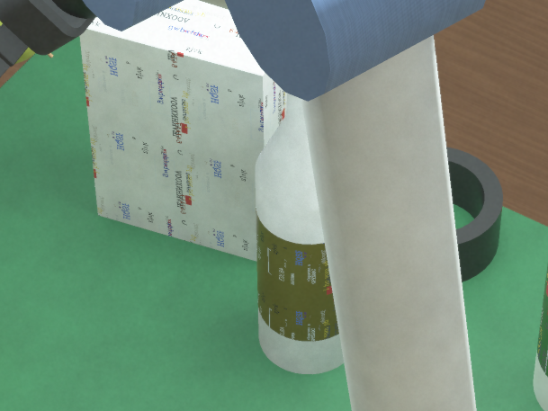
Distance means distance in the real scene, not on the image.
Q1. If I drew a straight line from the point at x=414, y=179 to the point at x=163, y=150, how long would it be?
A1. 59.3 centimeters.

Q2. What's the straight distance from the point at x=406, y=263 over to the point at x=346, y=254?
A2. 3.2 centimeters.

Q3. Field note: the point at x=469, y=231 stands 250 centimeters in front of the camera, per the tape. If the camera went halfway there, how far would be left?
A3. 125 centimeters.

